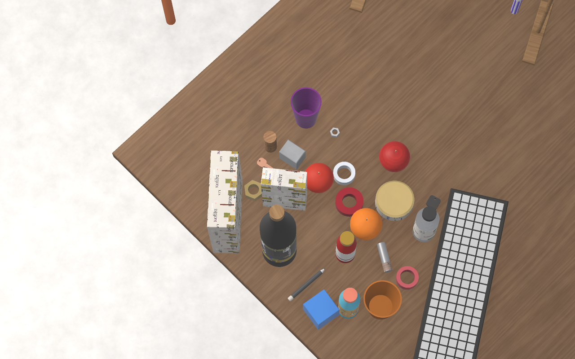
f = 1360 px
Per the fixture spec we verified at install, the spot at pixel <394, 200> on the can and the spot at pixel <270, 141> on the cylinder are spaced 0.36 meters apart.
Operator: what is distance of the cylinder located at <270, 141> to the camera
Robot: The camera is 3.57 meters from the cylinder located at <270, 141>.
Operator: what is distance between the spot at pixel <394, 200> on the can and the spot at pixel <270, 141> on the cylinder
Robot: I get 0.36 meters.
